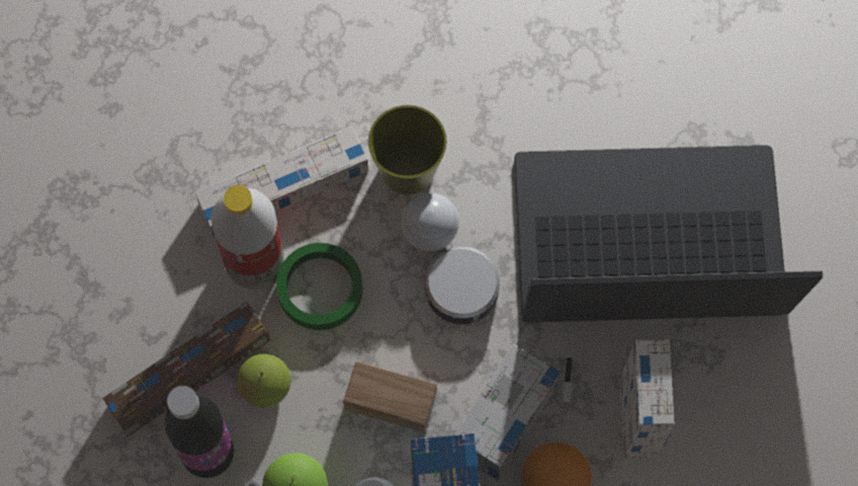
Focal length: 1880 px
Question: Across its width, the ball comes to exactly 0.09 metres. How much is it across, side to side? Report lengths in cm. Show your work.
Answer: Actual span = 9.0 cm, as given
So the width is 9.0 cm.
